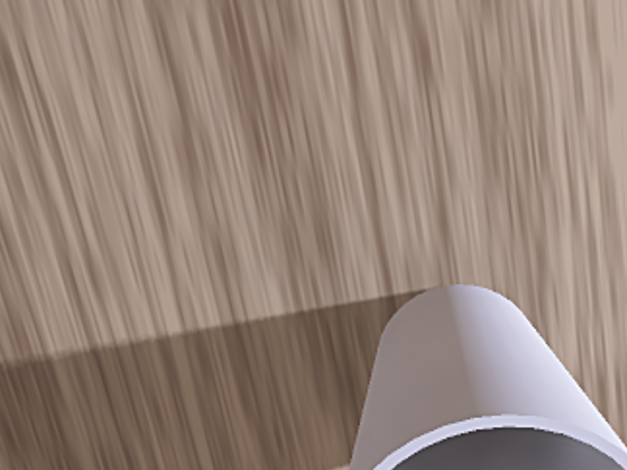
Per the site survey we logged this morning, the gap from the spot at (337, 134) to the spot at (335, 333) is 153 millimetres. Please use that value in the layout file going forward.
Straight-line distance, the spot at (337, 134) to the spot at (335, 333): 153 millimetres.
